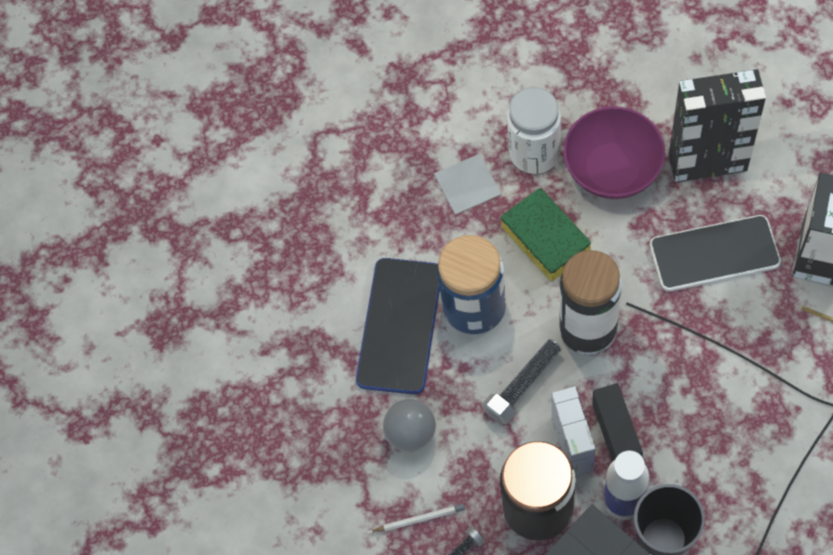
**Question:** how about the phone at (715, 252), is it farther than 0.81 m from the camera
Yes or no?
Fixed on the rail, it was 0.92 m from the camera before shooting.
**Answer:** Yes

